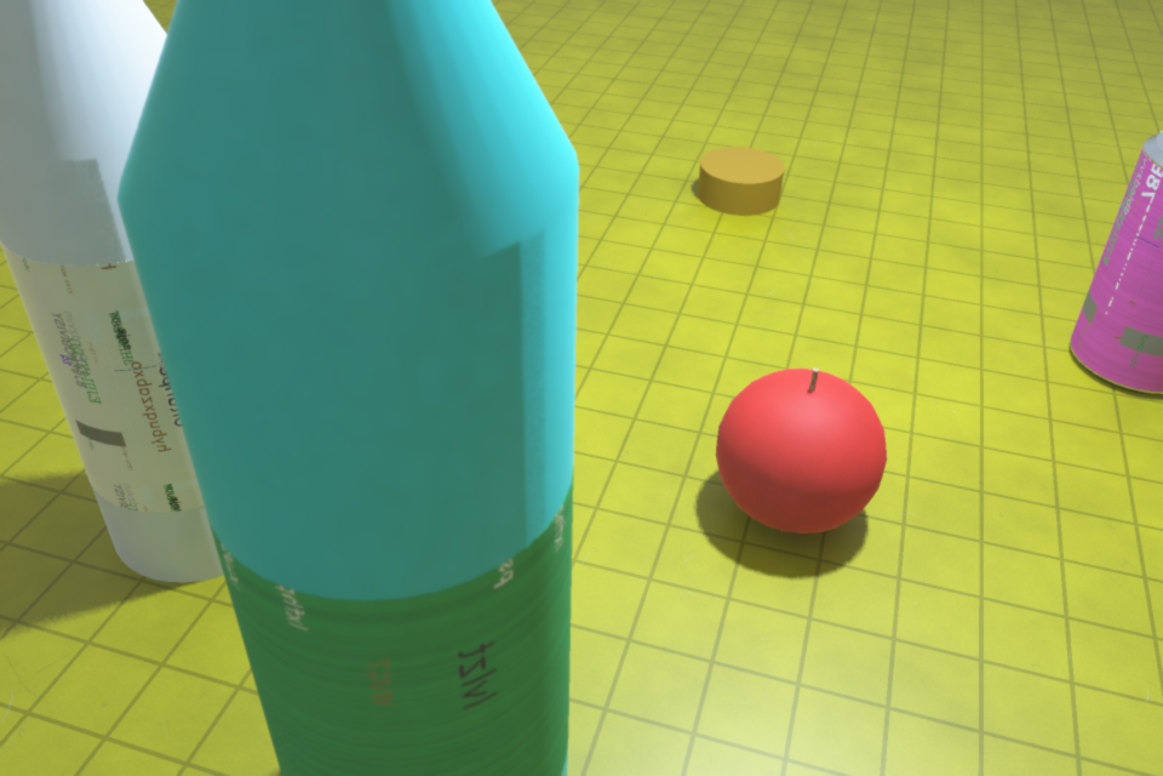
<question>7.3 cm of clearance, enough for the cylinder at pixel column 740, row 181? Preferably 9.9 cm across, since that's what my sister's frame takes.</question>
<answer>yep</answer>
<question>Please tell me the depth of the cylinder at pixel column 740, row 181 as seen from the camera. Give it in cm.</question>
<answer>66.4</answer>
